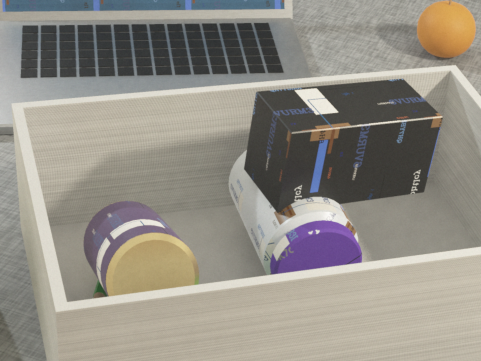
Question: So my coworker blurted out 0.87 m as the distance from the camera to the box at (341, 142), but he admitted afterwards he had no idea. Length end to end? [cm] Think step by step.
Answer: Depth ≈ 96.9 cm
Edge pixels: (246, 153), (437, 137)
Size in the image = √((437 − 246)² + (153 − 137)²) = 192 px
Focal length ≈ 1240 px
Actual size = depth × size in the image / focal length = 96.9 × 192 / 1240 = 15.0 cm
